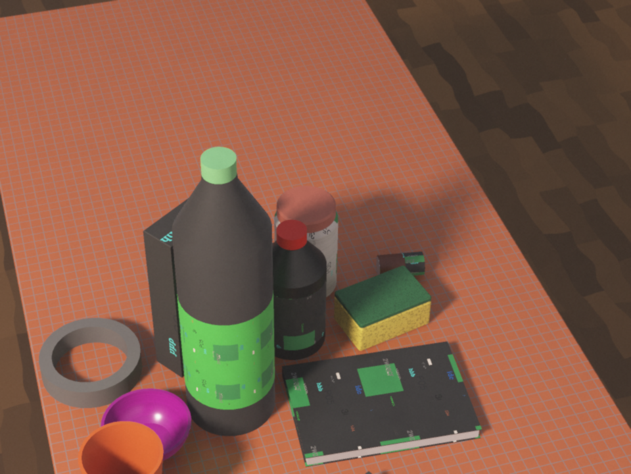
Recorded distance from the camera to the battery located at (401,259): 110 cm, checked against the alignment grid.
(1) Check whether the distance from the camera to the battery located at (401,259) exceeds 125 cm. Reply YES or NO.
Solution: NO
